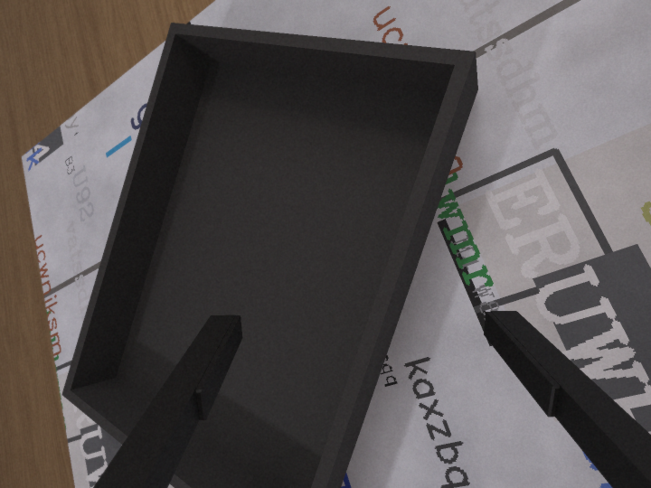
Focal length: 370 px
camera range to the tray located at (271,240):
26.5 centimetres
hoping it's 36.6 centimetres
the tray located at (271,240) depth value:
26.5 centimetres
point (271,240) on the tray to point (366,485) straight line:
16.6 centimetres
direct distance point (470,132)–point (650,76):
8.6 centimetres
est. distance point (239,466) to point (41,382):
173.9 centimetres
